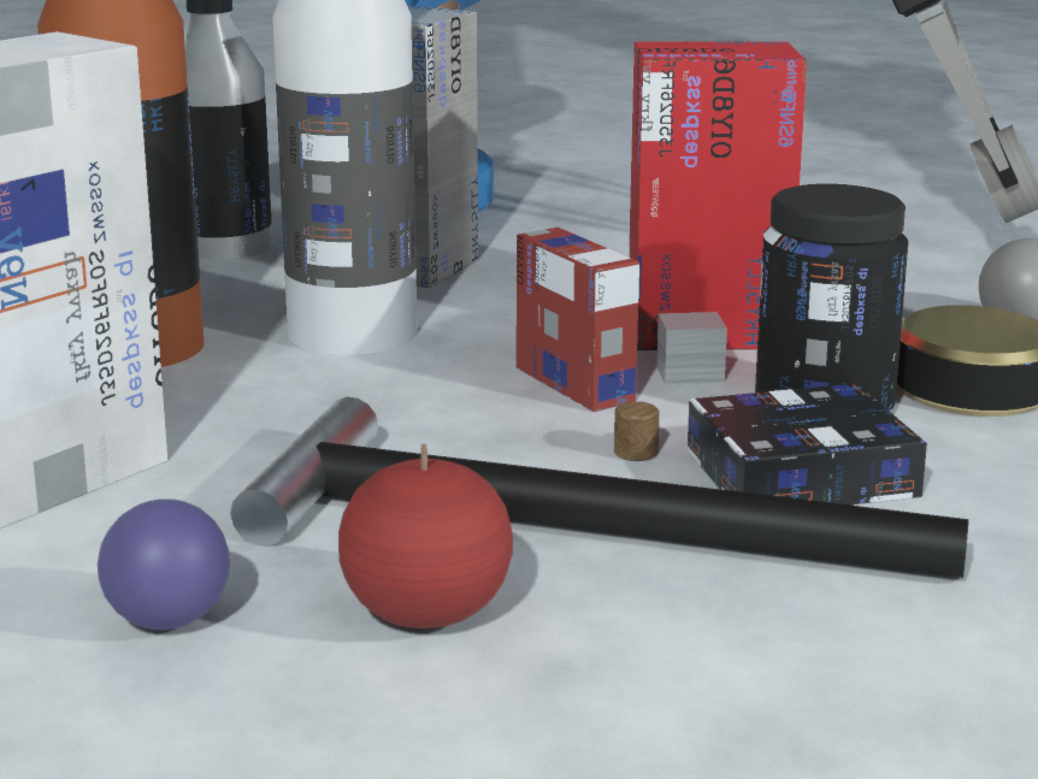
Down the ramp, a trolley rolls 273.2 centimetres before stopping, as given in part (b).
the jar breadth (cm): 7.1
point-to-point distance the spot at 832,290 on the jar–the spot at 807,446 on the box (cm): 9.6
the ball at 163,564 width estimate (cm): 4.9
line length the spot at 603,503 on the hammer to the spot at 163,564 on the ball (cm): 19.4
